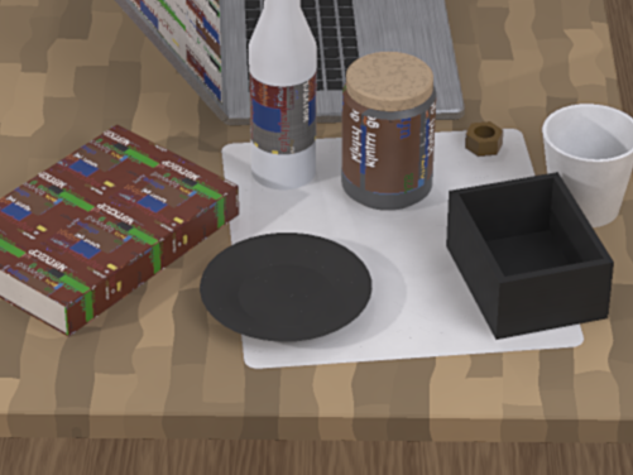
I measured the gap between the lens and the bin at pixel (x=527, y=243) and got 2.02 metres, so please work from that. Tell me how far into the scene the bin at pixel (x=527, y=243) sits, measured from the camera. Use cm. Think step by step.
Distance from the camera ≈ 202.0 cm (given)
Answer: 202.0 cm
